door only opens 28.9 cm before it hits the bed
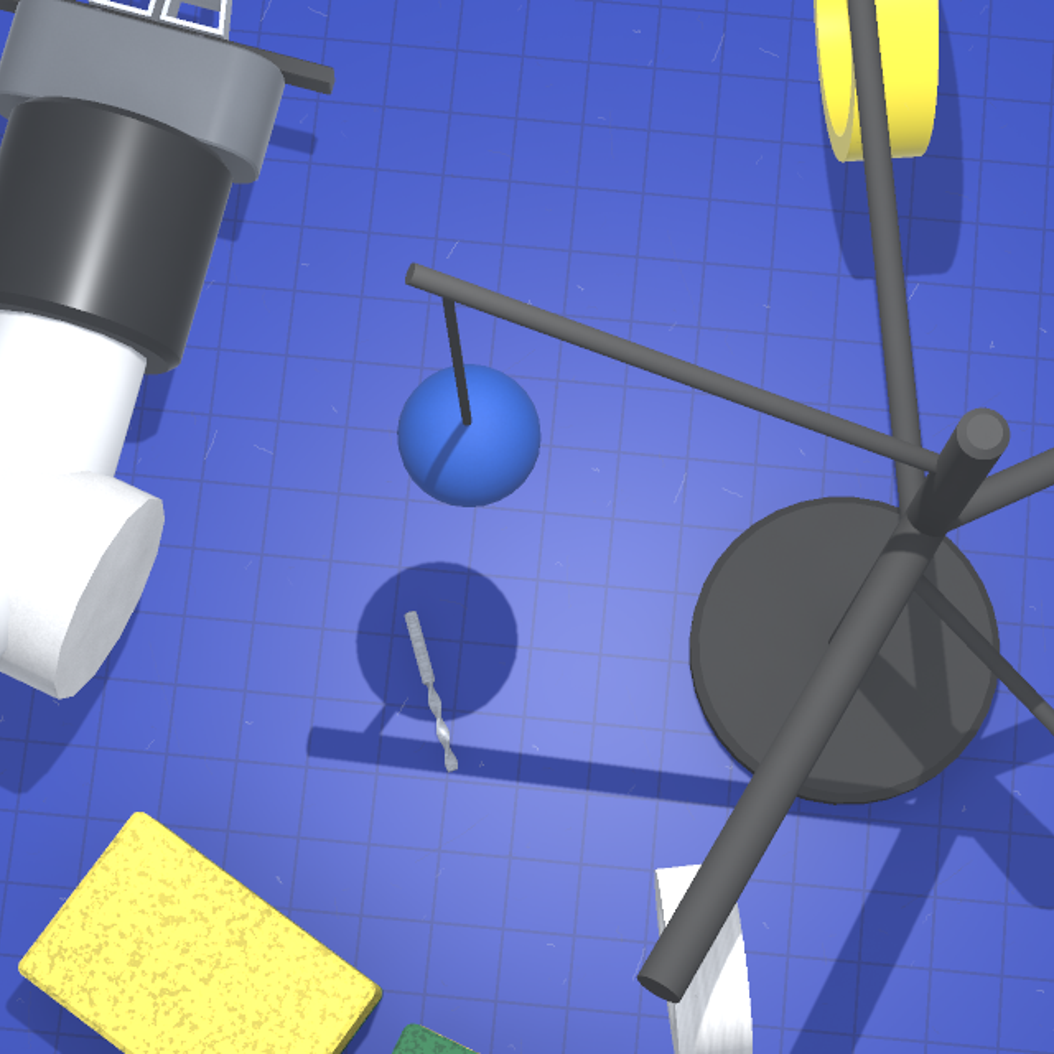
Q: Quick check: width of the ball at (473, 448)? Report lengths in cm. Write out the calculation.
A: Distance from the camera: about 68.5 cm
Endpoints: (397, 435), (539, 435)
Size in pixels = 539 - 397 = 142 px
Focal length: about 2510 px
True size = distance from the camera * size in pixels / focal length = 68.5 * 142 / 2510 = 3.9 cm
